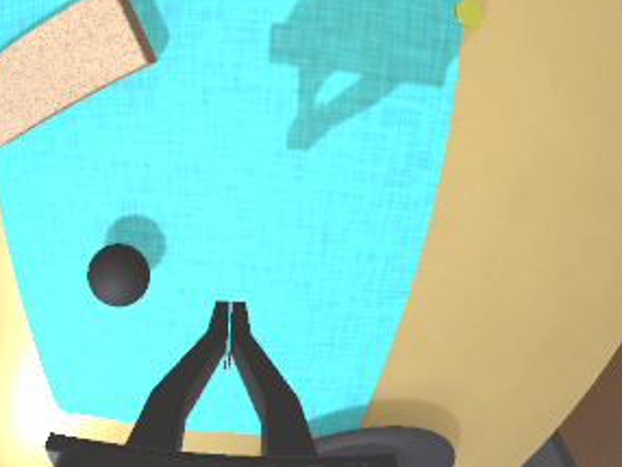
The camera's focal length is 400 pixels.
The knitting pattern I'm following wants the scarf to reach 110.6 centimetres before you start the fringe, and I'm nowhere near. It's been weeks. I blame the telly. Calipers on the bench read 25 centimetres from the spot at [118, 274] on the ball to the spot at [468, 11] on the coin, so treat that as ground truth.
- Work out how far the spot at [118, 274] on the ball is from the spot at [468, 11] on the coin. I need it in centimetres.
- 25 centimetres
